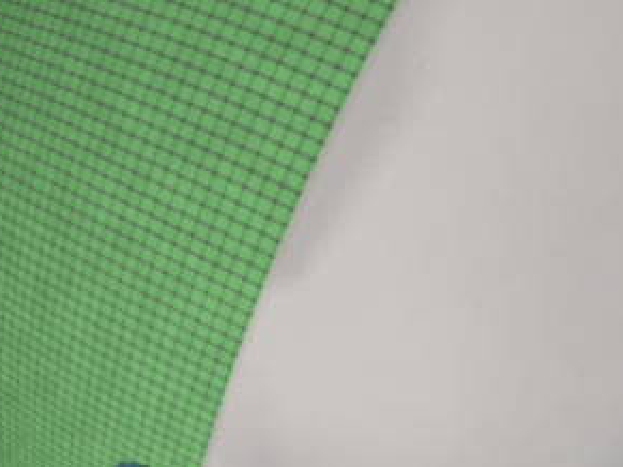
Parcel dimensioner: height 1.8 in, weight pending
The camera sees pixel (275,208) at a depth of 33.5 in.
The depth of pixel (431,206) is 4.2 in.
